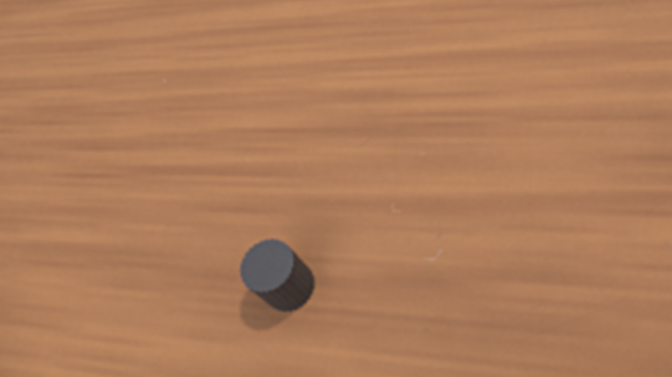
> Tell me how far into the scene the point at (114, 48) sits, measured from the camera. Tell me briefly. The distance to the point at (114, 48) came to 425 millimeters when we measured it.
The camera is 425 millimeters from the point at (114, 48).
